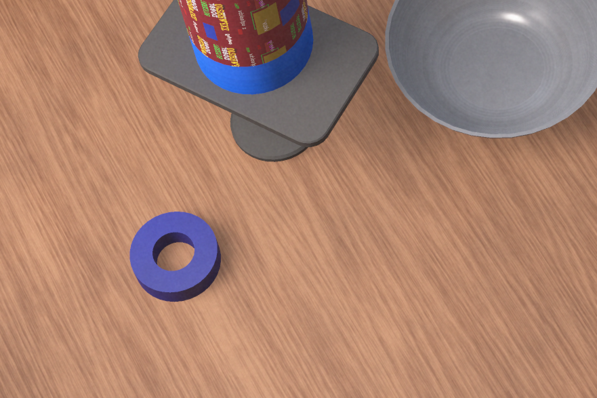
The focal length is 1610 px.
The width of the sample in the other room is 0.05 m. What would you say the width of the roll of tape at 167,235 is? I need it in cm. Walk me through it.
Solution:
Distance ≈ 121.8 cm
Opposite edges: (136, 276), (215, 236)
Apparent size = sqrt((215 - 136)^2 + (276 - 236)^2) = 89 px
Physical size = distance * apparent size / focal length = 121.8 * 89 / 1610 = 6.7 cm
